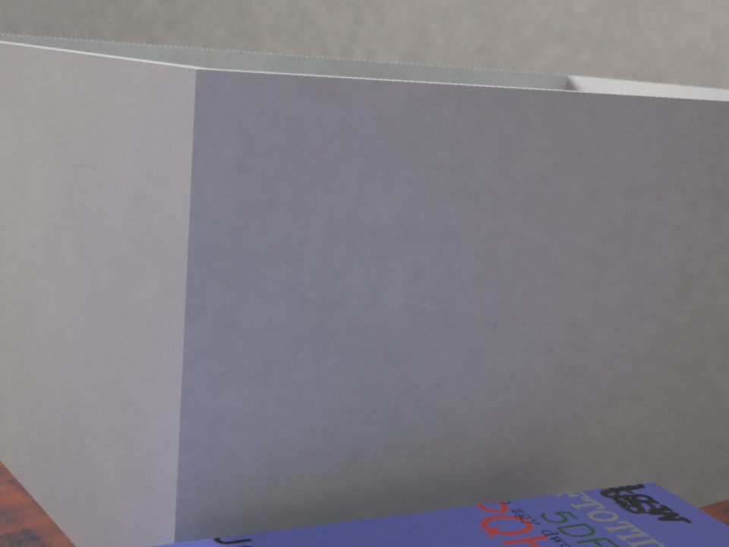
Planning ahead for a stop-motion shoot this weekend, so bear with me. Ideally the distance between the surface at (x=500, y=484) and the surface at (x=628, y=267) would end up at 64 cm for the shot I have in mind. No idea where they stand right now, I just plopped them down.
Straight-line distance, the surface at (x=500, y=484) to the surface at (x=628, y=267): 7 cm.
